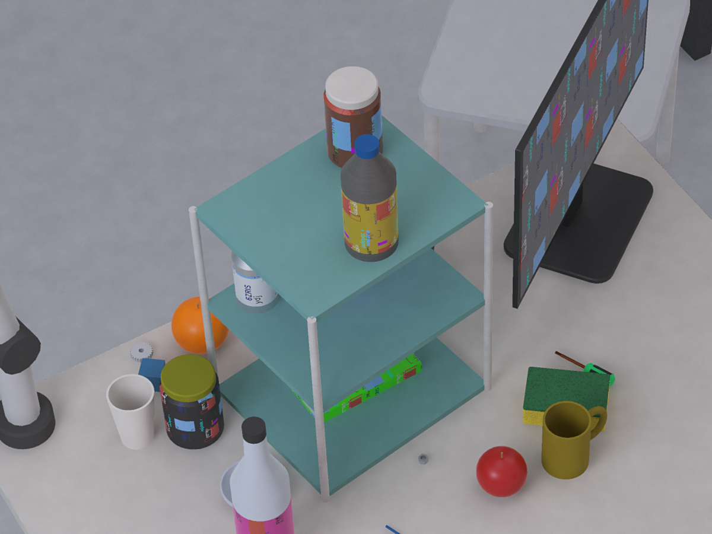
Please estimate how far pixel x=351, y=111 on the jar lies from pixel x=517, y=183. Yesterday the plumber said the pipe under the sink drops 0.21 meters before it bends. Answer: I get 0.26 meters.
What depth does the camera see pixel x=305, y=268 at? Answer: I'd say 3.14 meters.
